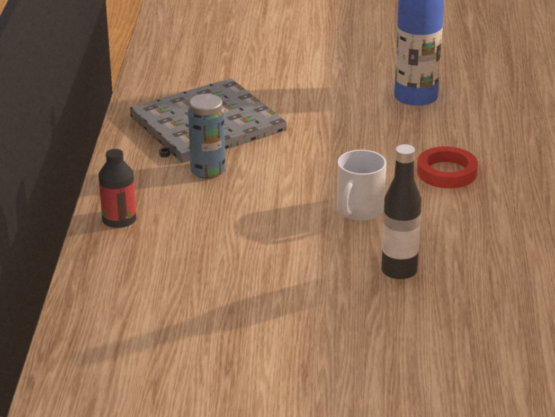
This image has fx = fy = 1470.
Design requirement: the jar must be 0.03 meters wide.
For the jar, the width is 0.06 meters.
